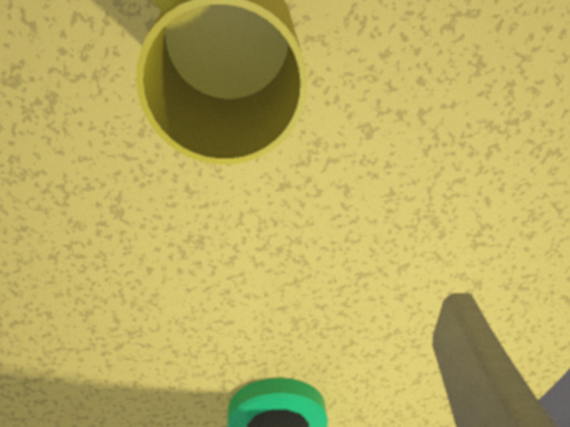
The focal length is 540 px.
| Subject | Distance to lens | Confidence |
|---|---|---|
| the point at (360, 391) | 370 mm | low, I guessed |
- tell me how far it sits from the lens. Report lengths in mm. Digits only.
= 475
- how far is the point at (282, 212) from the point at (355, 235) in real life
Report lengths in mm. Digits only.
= 56
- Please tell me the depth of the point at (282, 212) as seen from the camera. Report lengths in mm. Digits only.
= 370
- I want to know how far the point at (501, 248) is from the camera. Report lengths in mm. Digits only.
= 398
